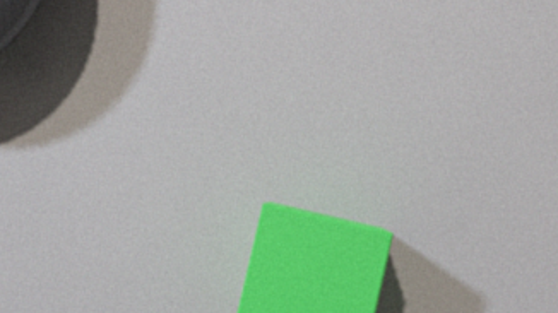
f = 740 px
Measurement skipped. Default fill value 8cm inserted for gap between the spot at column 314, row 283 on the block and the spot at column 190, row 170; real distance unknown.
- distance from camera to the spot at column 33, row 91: 35cm
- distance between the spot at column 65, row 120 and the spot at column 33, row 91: 2cm
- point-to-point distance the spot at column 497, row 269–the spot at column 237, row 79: 15cm
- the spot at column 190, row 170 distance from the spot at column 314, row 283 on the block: 9cm
